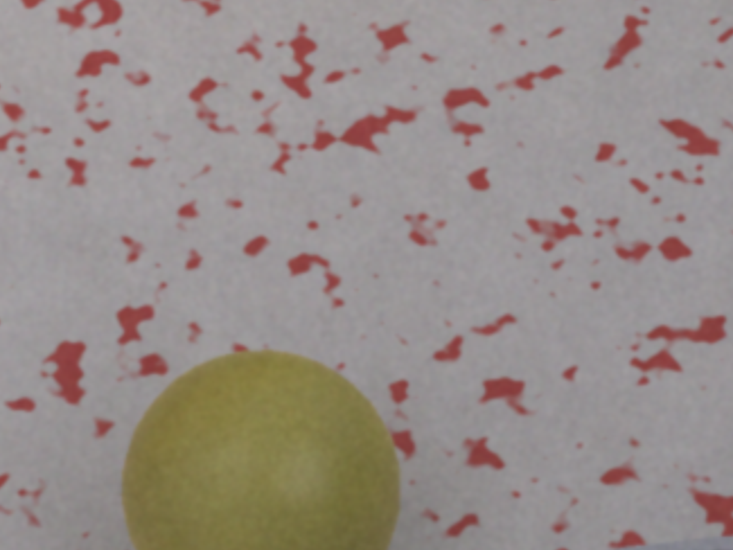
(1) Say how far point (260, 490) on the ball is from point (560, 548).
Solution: approx. 8.1 centimeters
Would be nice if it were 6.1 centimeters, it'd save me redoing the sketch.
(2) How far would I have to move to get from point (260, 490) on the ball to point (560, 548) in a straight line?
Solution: approx. 8.1 centimeters
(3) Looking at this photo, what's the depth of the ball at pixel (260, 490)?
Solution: approx. 102.7 centimeters
